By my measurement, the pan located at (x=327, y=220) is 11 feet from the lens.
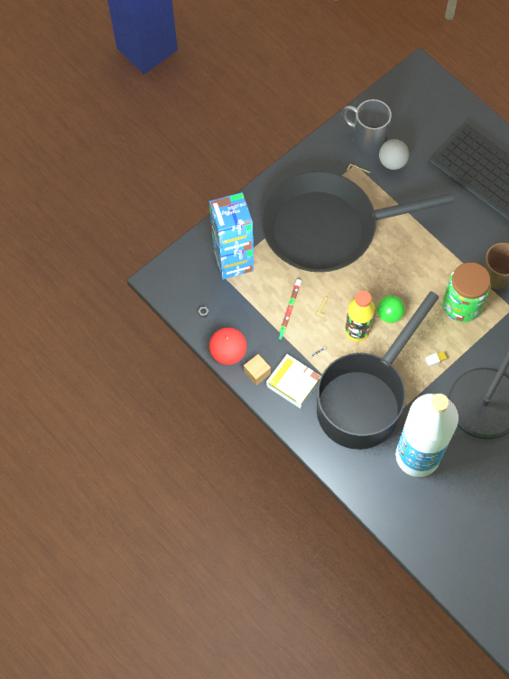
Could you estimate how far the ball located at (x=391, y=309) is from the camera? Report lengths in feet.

10.4 feet.

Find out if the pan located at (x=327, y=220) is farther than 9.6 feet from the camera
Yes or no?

Yes.

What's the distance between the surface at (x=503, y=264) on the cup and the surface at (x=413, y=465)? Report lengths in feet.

2.2 feet.

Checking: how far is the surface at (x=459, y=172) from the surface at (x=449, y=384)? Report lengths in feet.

2.1 feet.

